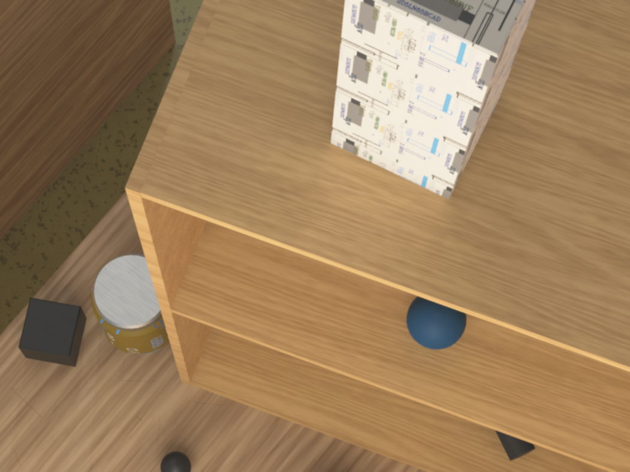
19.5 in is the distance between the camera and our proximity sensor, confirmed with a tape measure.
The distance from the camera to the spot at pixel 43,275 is 93.7 in.
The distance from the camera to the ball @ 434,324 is 44.3 in.
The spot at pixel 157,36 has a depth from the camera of 94.5 in.
